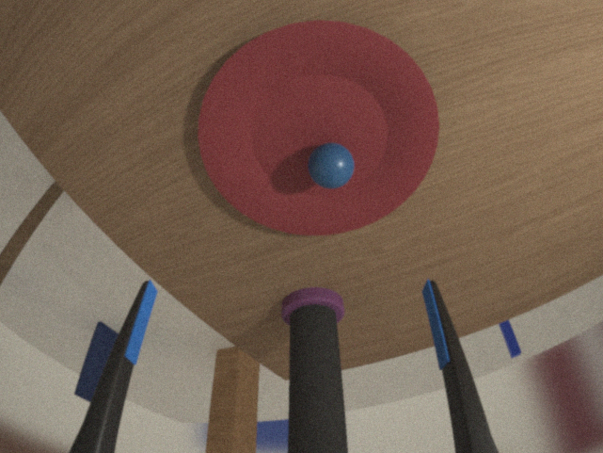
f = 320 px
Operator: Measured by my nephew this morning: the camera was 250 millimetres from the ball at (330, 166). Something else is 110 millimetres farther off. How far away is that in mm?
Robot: 360 millimetres.
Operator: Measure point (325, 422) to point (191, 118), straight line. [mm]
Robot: 326 millimetres.
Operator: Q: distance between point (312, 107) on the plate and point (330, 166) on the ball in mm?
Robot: 52 millimetres.
